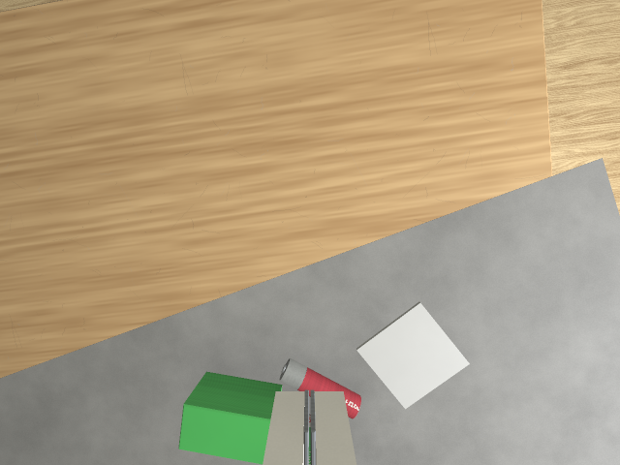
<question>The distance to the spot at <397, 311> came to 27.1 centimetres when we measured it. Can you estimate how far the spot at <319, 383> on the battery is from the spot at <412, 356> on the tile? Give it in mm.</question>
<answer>I get 88 mm.</answer>
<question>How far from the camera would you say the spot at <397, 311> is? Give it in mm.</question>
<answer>From what you told me, 271 mm.</answer>
